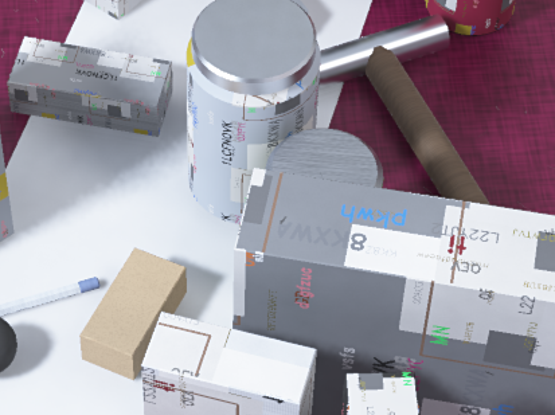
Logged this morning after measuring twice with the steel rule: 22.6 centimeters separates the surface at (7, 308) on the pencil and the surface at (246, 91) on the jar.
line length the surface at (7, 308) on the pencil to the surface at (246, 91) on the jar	22.6 centimeters
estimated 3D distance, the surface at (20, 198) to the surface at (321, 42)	26.9 centimeters
